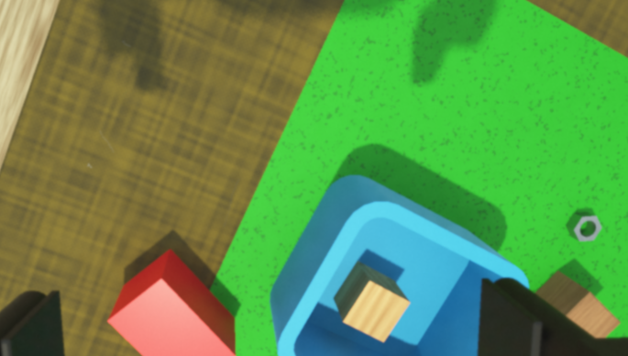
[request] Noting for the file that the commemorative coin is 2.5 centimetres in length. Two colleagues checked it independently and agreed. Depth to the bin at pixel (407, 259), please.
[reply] Its depth is about 31.1 centimetres.
